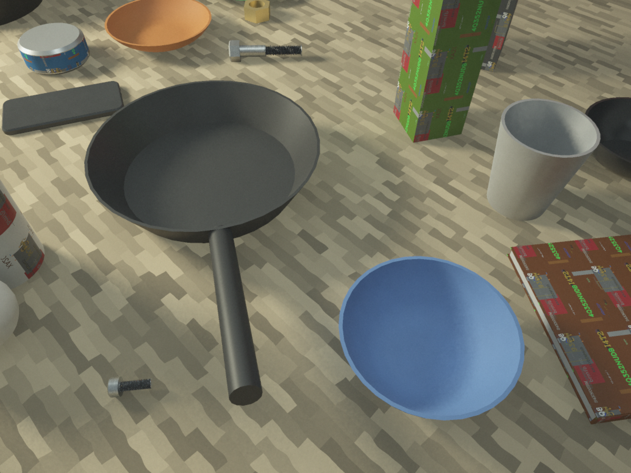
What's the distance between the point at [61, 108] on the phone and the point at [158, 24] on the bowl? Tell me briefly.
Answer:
Looks like 236 mm.
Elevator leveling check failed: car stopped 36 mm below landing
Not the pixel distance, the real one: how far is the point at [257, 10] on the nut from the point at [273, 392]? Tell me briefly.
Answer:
My estimate is 603 mm.
